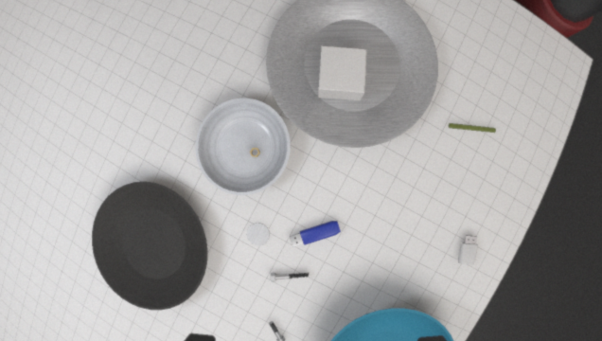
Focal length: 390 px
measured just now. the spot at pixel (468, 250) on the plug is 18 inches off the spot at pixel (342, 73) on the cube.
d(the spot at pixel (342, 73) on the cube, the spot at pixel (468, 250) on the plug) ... 18 inches.
